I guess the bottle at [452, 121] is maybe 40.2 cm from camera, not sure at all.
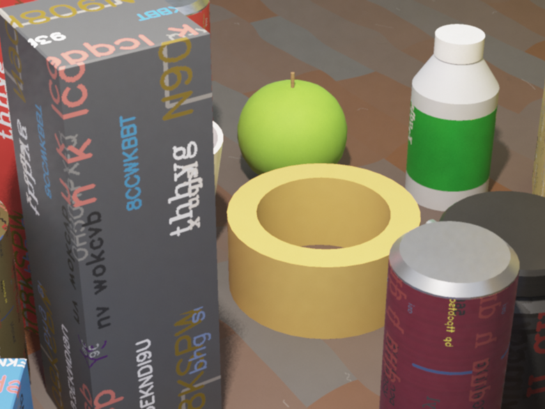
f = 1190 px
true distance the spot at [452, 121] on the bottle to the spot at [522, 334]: 22.4 cm
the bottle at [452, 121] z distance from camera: 72.7 cm
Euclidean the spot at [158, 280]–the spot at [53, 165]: 7.3 cm
